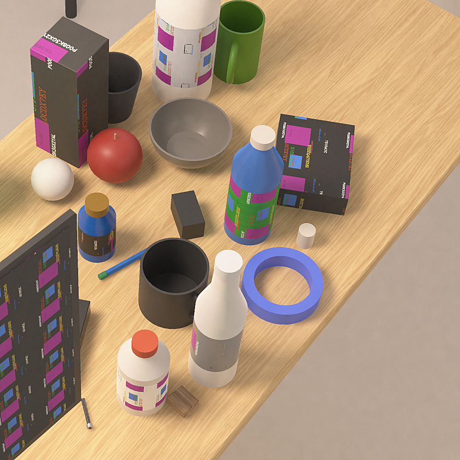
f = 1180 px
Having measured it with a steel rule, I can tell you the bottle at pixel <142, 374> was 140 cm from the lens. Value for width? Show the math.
Depth ~ 140.0 cm (your figure)
Edge pixels: (116, 371), (168, 374)
Size in the image = sqrt((168 - 116)**2 + (374 - 371)**2) = 52 px
Physical size = depth * size in the image / focal length = 140.0 * 52 / 1180 = 6.2 cm
